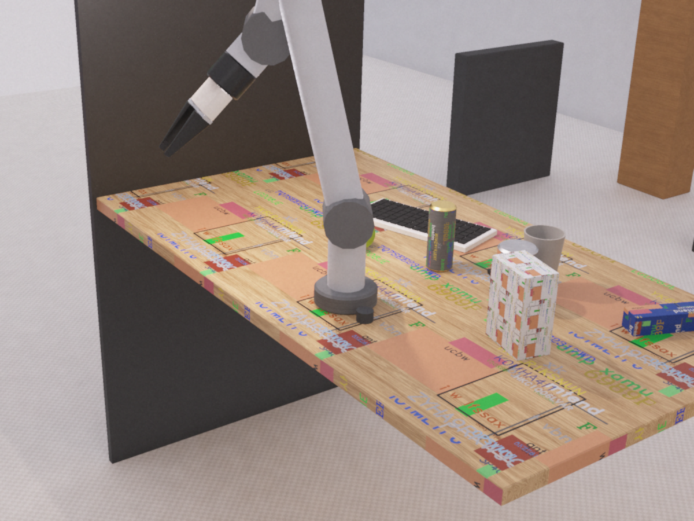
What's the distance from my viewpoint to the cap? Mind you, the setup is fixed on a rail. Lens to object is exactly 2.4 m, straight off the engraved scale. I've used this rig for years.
2.4 m
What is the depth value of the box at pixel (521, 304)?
2.22 m
